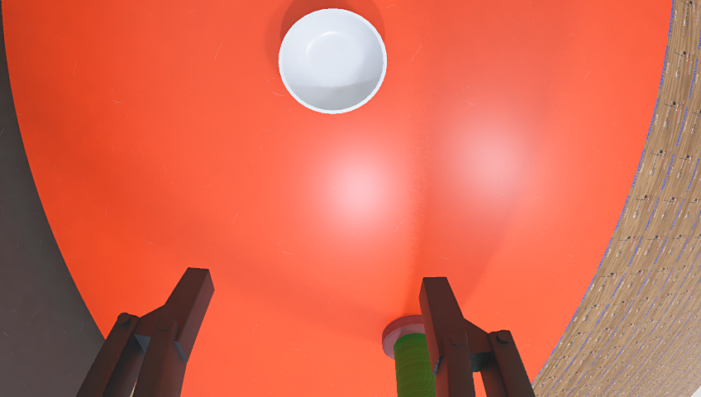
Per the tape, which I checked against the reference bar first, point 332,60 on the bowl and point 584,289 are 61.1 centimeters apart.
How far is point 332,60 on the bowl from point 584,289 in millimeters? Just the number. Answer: 611
